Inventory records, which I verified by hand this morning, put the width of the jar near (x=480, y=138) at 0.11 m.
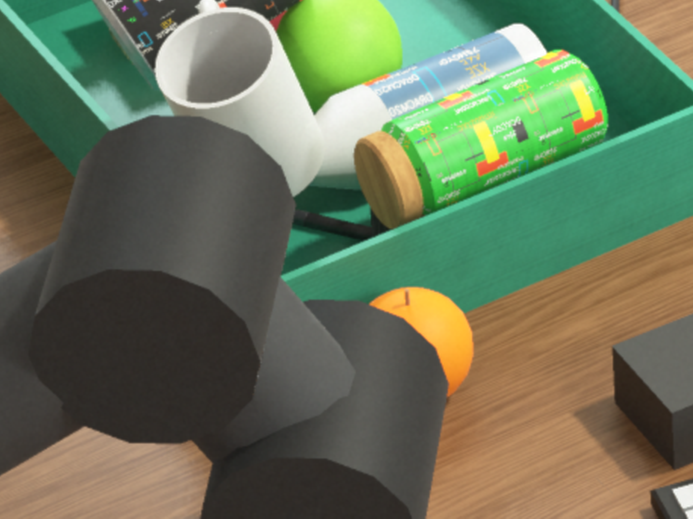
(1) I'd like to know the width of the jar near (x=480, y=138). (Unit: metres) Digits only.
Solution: 0.11
